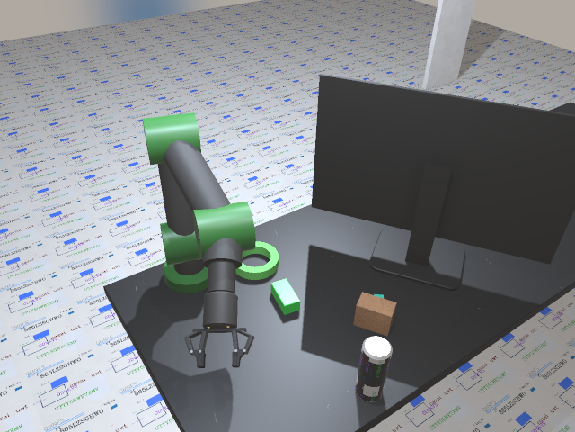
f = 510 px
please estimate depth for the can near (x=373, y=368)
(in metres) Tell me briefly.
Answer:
Maybe 0.904 meters.
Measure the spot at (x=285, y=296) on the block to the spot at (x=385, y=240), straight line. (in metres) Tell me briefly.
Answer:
It comes to 0.345 meters.
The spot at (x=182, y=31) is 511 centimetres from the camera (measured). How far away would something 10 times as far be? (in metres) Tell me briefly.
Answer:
Going by the figure you gave, it's 51.1 meters.
